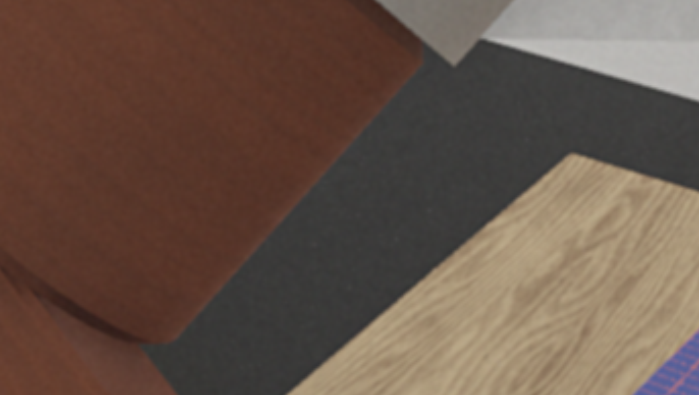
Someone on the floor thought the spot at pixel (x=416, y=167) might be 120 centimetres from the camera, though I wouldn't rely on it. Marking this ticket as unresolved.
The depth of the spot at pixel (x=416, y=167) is 435.9 centimetres.
